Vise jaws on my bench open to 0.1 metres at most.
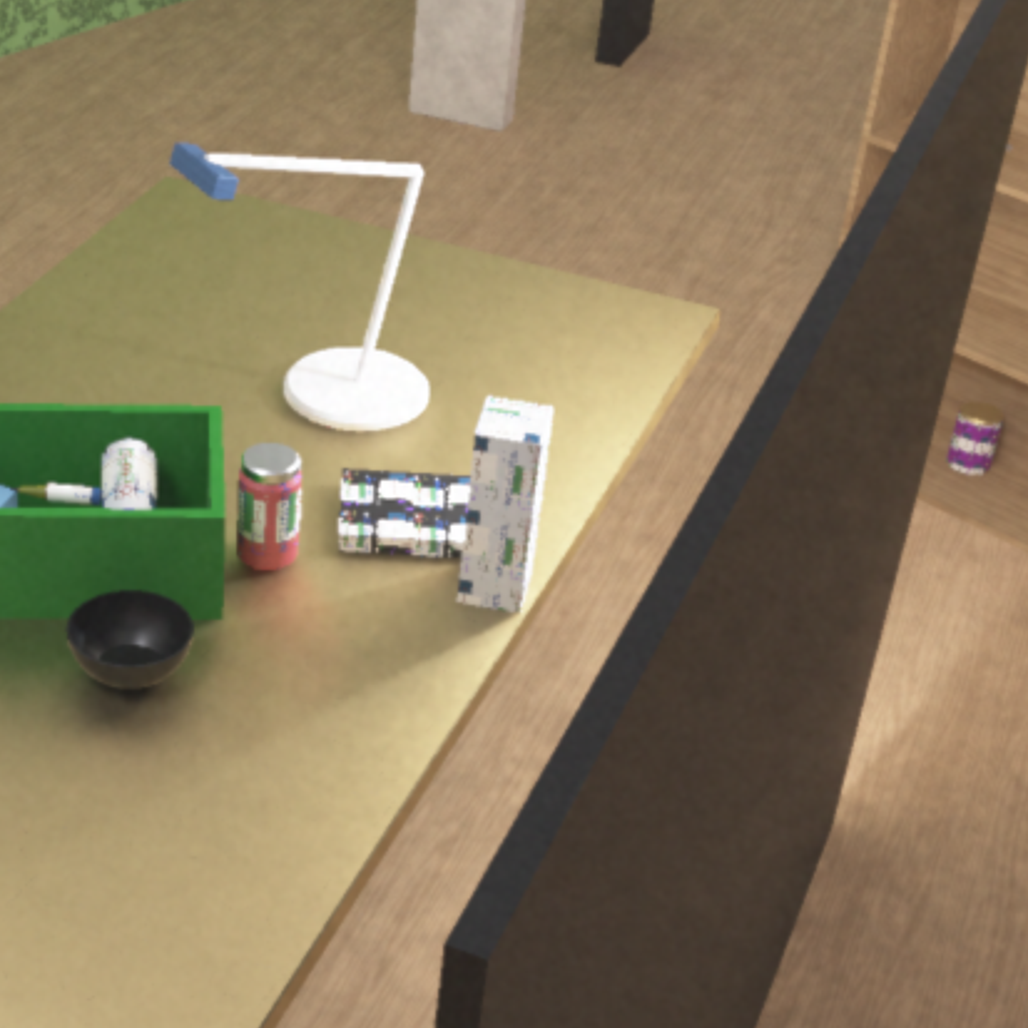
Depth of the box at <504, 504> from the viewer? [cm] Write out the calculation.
Physical size ≈ 20.6 cm
Edges: (489, 606), (516, 401)
Size in pixels = √((516 - 489)² + (606 - 401)²) = 207 px
Focal length ≈ 2100 px
Distance from the camera = focal length · physical size / size in pixels = 2100 · 20.6 / 207 = 209.0 cm
